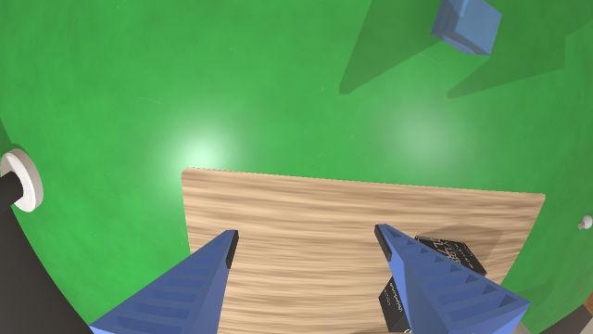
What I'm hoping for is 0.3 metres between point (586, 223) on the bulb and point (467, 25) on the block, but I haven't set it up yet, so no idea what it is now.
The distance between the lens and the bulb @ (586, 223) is 0.28 metres.
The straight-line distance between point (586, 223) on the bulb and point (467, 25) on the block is 0.46 metres.
